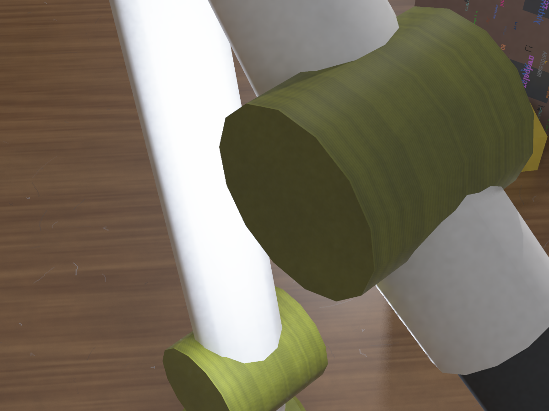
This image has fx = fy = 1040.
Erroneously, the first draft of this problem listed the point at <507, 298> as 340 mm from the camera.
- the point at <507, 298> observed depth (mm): 307
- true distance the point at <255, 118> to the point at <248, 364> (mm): 296
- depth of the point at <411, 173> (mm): 282
